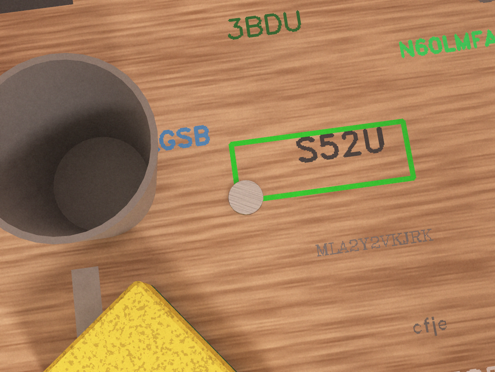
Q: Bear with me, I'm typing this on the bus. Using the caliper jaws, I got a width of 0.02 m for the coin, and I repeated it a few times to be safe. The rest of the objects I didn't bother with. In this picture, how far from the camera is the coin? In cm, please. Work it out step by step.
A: True size = 2.0 cm (given)
Opposite edges: (230, 205), (261, 189)
Size in the image = √((261 - 230)² + (205 - 189)²) = 35 px
Focal length ≈ 680 px
Distance from the camera = focal length · true size / size in the image = 680 · 2.0 / 35 = 38.9 cm
